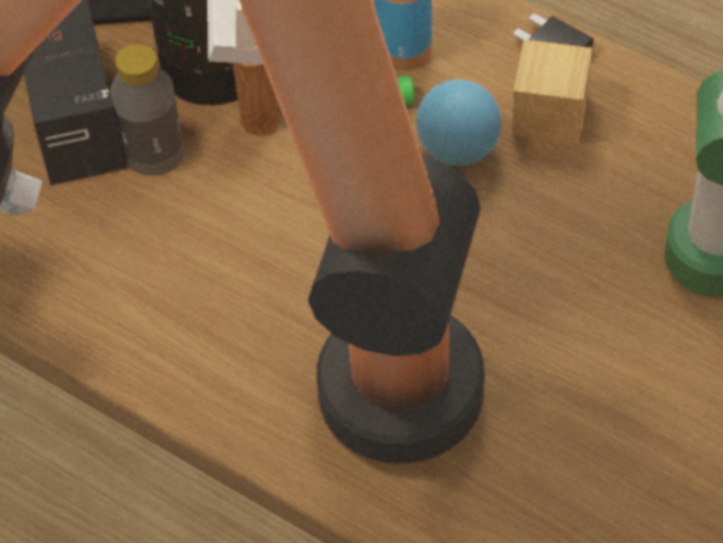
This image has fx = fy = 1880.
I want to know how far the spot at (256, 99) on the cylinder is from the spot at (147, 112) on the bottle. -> ~0.092 m.
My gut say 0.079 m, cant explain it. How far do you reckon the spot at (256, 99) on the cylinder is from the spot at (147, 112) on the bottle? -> ~0.092 m.
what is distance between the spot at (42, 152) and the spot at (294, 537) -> ~0.812 m.
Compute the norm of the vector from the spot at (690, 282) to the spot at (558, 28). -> ~0.27 m.
